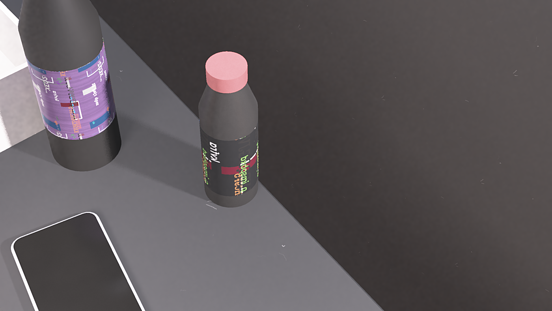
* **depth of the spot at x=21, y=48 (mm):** 754
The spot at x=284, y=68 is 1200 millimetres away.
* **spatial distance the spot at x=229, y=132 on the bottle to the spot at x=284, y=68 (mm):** 573
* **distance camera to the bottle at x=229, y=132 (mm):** 638
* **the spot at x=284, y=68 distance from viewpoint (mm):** 1200
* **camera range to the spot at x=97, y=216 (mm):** 700
